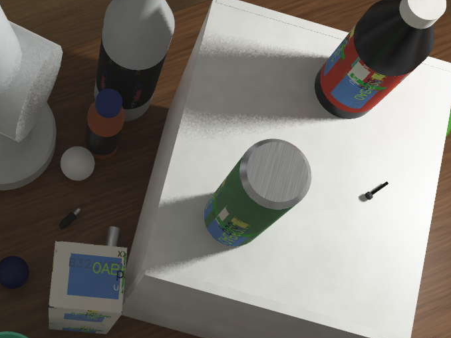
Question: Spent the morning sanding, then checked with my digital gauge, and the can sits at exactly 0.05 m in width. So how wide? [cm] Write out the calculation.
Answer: Physical size = 5.0 cm (your figure)
No estimate is needed, so the answer is 5.0 cm.
